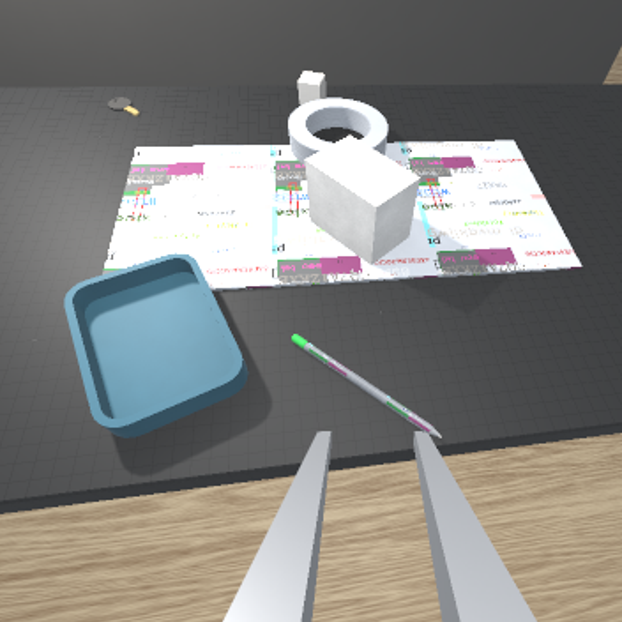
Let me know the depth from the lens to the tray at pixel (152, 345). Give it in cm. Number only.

34

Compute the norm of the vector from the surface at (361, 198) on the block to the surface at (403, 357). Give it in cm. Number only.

13.9

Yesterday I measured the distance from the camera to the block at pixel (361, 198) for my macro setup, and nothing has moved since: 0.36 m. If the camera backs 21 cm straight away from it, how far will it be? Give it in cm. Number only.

57

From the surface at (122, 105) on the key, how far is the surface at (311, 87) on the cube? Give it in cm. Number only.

24.8

